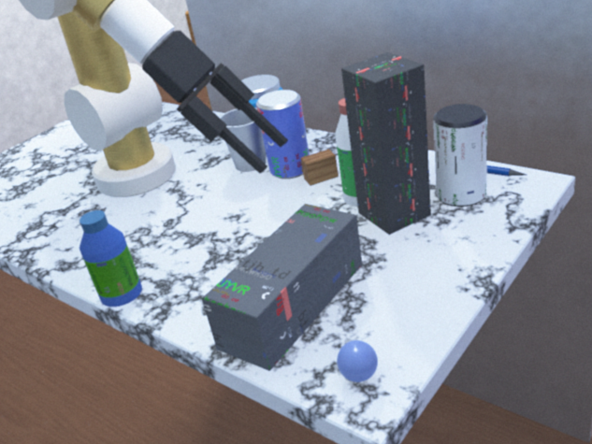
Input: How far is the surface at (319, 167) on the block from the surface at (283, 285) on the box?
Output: Around 33.8 cm.
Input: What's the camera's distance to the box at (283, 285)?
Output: Around 65.5 cm.
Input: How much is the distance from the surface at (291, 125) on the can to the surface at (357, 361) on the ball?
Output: Around 44.1 cm.
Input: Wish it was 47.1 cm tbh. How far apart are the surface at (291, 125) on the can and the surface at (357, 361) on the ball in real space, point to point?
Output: Around 44.1 cm.
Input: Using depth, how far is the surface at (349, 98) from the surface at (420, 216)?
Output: Around 18.3 cm.
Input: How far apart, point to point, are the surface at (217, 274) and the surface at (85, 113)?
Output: Around 34.8 cm.
